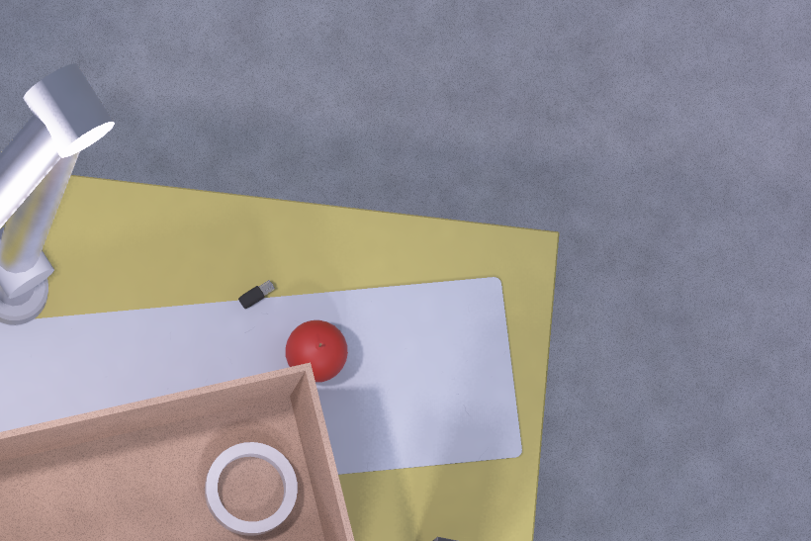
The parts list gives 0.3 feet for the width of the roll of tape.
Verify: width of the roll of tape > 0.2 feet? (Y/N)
Y.

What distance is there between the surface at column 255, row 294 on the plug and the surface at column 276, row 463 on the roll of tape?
0.6 feet.

